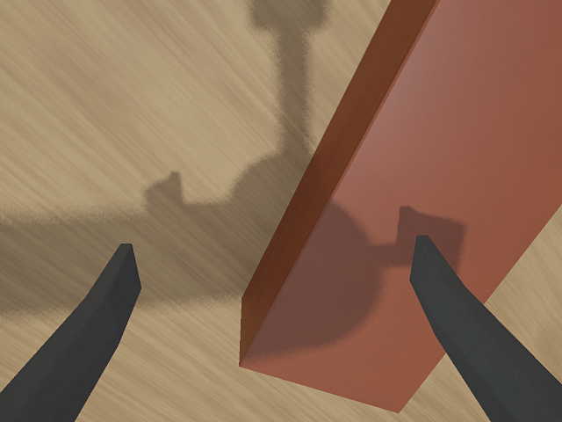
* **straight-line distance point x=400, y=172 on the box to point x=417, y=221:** 2.3 cm
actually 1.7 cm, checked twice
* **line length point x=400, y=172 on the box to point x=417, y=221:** 1.7 cm
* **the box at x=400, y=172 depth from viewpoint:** 12.3 cm
